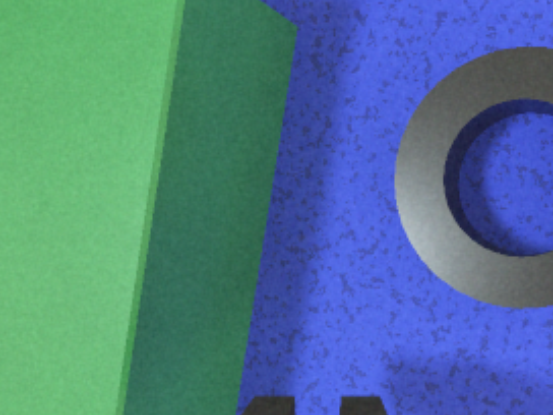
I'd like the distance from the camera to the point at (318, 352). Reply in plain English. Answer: Along the camera's viewing axis, the point at (318, 352) is 7.2 in out.
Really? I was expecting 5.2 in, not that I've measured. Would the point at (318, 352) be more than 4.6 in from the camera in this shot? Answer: Yes
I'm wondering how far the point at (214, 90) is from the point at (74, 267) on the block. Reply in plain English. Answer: A straight line from the point at (74, 267) on the block to the point at (214, 90) would be 1.7 in long.
